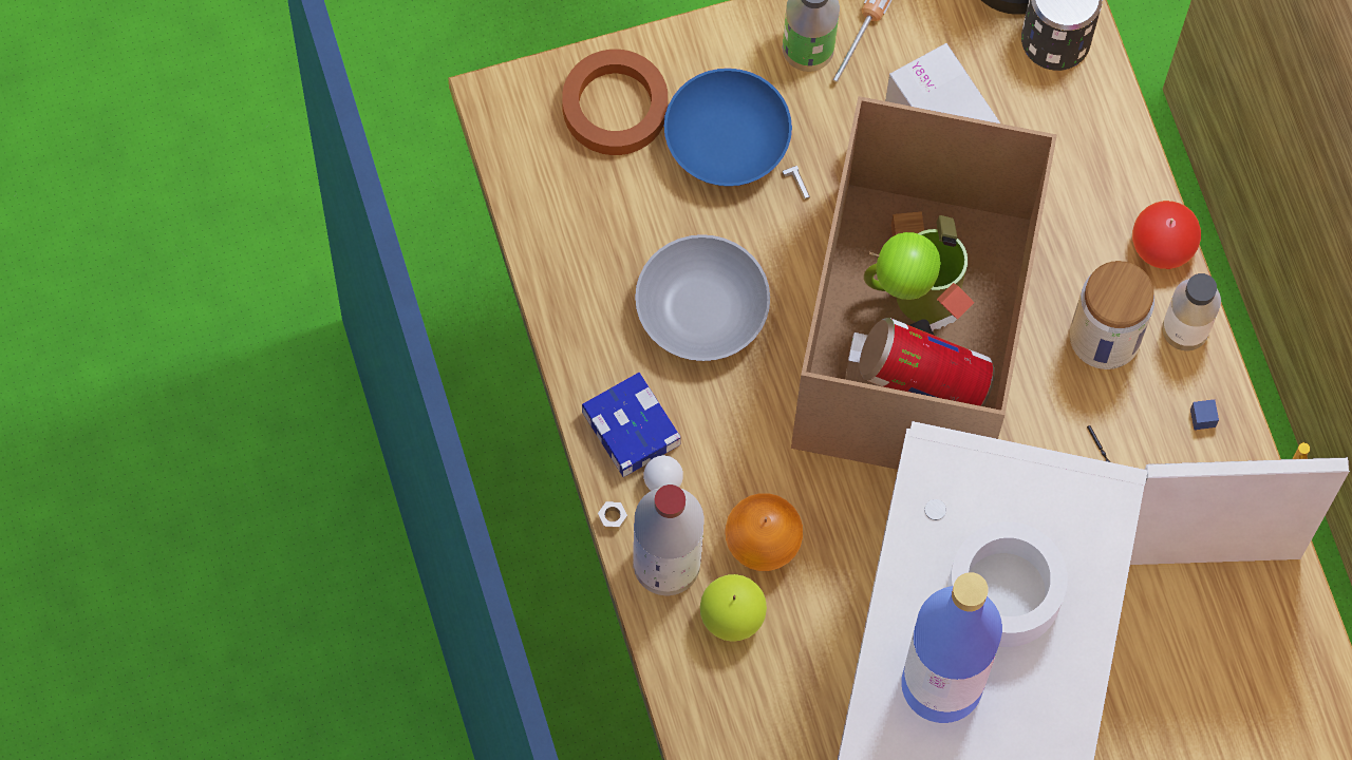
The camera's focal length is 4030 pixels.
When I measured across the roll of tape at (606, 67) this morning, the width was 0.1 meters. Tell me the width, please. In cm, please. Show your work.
Actual size ≈ 10.0 cm (your figure)
No estimate is needed, so the answer is 10.0 cm.
